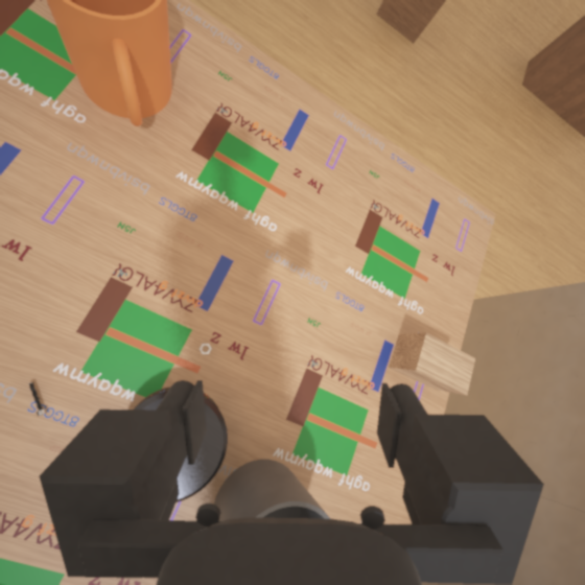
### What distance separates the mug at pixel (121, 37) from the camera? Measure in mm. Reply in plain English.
The z-distance from the camera to the mug at pixel (121, 37) is 229 mm.

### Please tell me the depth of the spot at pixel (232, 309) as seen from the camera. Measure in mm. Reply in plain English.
Relative to the camera, the spot at pixel (232, 309) sits at a depth of 311 mm.

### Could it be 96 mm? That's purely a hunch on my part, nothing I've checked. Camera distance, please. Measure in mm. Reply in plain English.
Measured from the camera, the spot at pixel (232, 309) is 311 mm away.

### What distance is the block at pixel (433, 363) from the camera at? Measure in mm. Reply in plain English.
The block at pixel (433, 363) has a depth from the camera of 322 mm.

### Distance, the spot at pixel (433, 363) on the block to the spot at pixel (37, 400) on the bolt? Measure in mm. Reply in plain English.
Going straight from the spot at pixel (433, 363) on the block to the spot at pixel (37, 400) on the bolt covers 354 mm.

